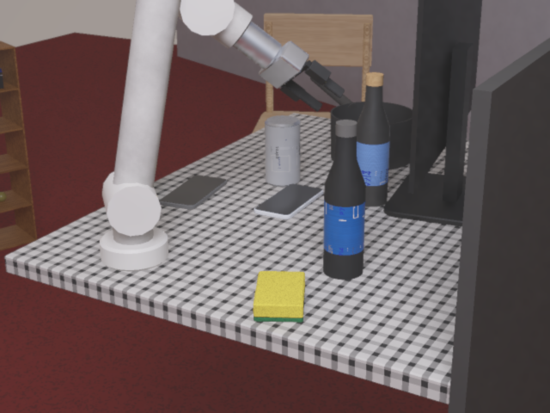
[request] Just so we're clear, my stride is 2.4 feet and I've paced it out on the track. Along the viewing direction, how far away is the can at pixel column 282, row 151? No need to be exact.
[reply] 5 feet
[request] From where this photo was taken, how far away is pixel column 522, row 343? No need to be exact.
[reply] 4 feet
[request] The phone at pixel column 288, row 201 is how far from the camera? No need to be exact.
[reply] 5 feet
